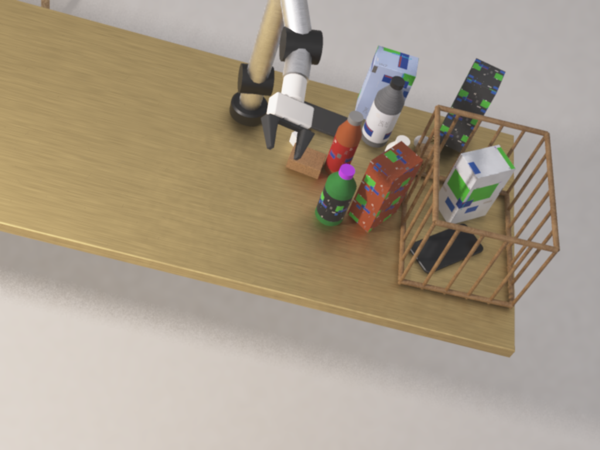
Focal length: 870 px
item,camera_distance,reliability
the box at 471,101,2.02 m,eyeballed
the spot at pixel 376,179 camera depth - 1.71 m
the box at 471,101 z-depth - 1.9 m
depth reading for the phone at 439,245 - 1.83 m
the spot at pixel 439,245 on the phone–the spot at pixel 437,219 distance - 0.25 m
